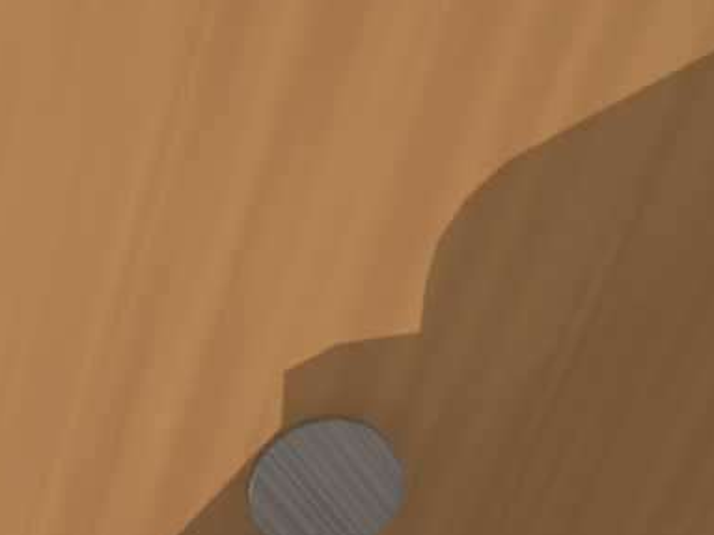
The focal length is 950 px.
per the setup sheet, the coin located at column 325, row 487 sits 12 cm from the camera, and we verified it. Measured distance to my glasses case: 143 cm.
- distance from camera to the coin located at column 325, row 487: 12 cm.
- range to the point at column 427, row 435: 12 cm.
